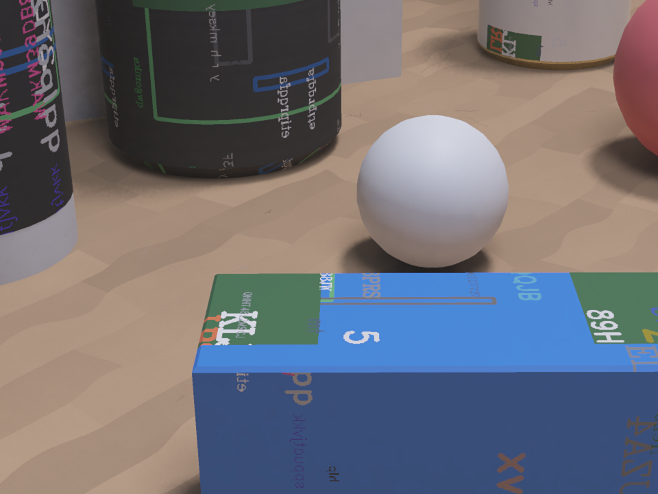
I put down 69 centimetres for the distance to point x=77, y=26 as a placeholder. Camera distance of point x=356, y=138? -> 43 centimetres
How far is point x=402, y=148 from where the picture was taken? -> 31.5 centimetres
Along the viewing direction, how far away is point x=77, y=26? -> 43.7 centimetres
